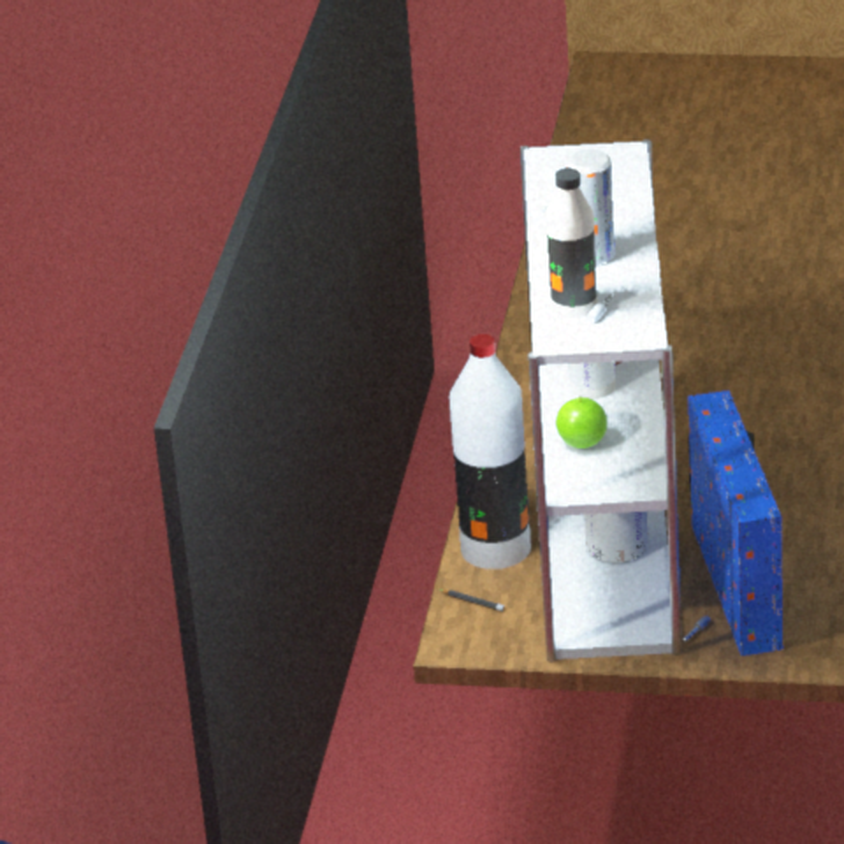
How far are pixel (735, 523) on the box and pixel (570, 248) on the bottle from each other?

0.39m

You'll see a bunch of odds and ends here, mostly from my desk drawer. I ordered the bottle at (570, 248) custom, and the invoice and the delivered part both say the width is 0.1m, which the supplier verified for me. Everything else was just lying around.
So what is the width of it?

0.1m

